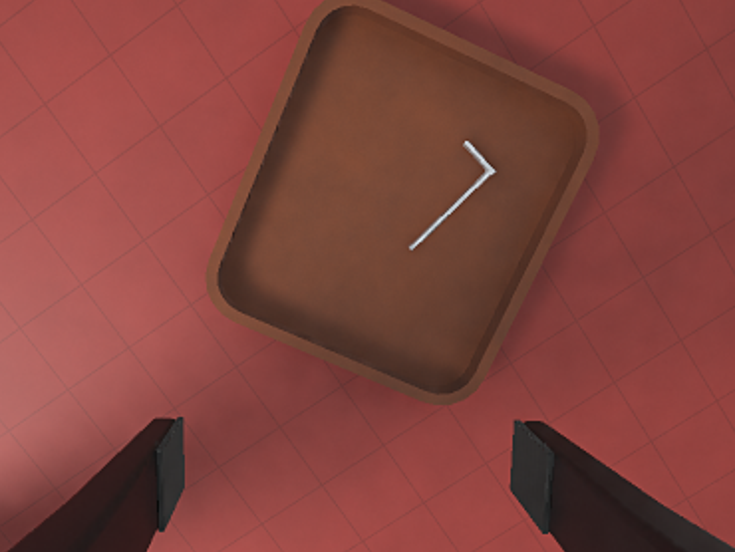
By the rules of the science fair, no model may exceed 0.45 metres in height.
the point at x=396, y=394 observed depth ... 0.45 metres
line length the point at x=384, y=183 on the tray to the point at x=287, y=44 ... 0.1 metres
